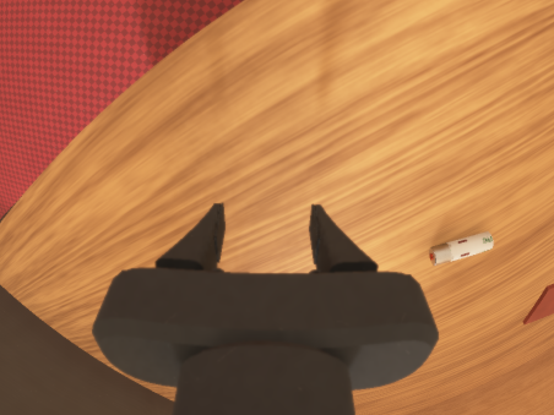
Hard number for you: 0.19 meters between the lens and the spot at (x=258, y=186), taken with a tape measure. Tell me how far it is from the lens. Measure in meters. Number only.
0.19
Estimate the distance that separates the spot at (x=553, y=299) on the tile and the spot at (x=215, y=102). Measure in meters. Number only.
0.437
